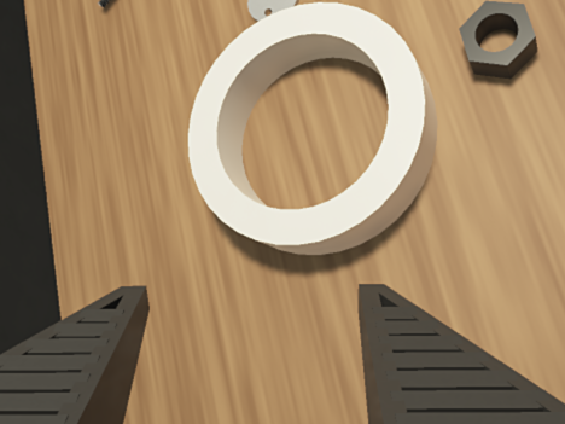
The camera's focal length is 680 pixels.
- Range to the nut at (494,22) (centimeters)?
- 26.8cm
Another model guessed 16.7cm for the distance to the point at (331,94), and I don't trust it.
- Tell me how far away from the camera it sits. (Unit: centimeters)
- 29.9cm
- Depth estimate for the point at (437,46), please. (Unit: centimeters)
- 28.3cm
